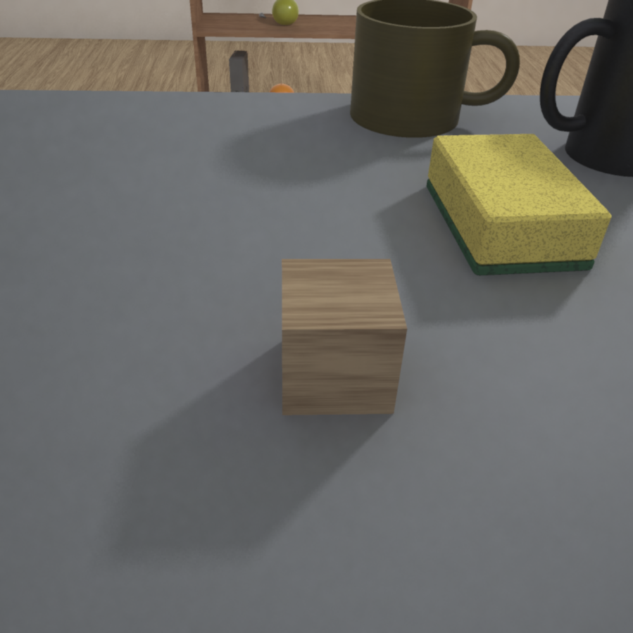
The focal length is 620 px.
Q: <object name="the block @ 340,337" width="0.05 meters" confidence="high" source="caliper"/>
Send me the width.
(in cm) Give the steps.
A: True size = 5.0 cm, as given
No estimate is needed, so the answer is 5.0 cm.
